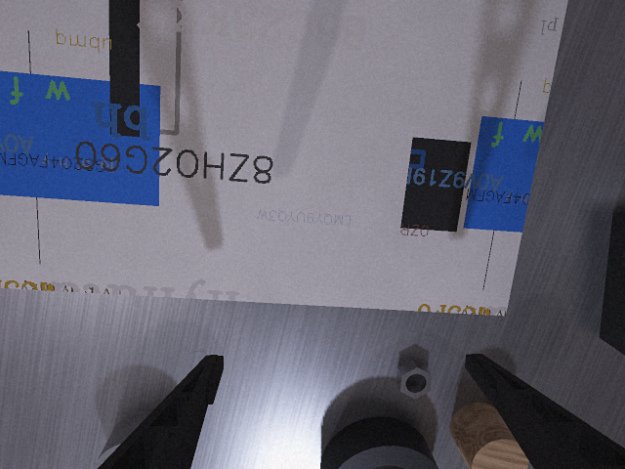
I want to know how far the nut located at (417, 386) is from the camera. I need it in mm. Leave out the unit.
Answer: 204
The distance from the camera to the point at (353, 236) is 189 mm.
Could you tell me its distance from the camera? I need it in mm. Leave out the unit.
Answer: 189
